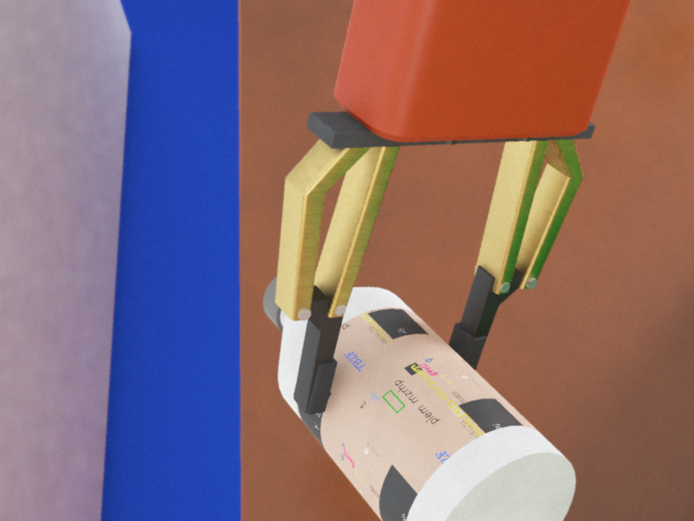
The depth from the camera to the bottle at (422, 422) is 379mm.
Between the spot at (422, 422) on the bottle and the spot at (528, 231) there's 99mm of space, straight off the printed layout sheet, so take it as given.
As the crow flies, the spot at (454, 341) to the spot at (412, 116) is 137mm.
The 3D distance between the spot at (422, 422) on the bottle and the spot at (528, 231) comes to 99mm.
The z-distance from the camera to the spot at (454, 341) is 447mm.
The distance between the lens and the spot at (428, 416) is 381mm.
